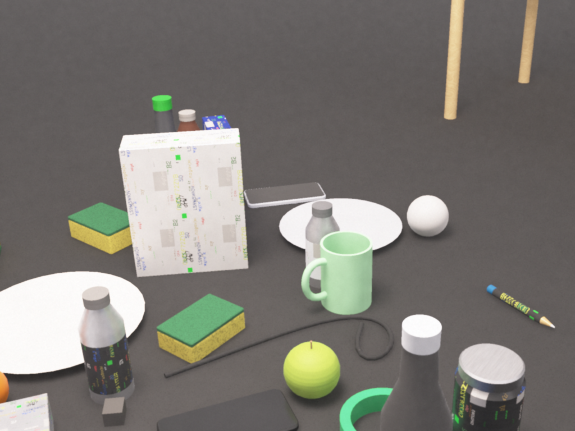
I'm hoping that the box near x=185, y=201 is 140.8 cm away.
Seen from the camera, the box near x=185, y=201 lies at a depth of 105.2 cm.
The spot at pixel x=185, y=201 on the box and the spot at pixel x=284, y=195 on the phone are 31.6 cm apart.
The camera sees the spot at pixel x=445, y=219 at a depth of 115.5 cm.
